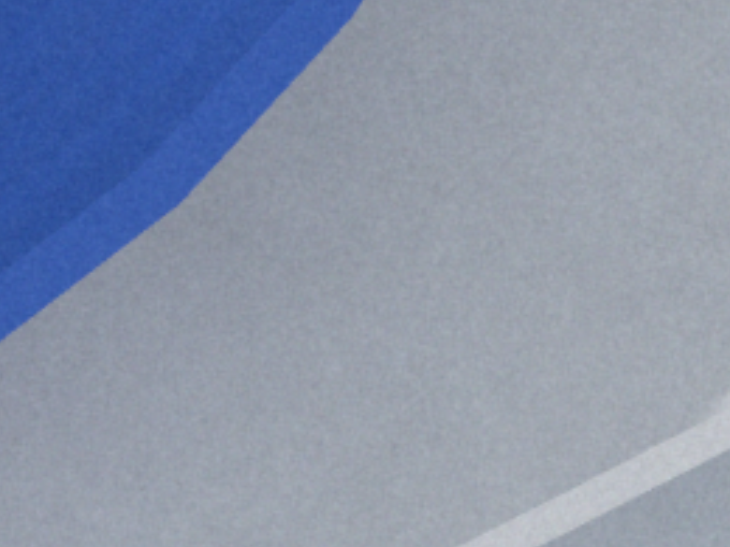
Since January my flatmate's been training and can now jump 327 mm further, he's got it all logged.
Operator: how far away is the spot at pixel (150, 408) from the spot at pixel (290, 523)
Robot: The distance is about 11 mm.
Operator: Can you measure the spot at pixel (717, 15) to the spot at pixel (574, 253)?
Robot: I'd say 17 mm.
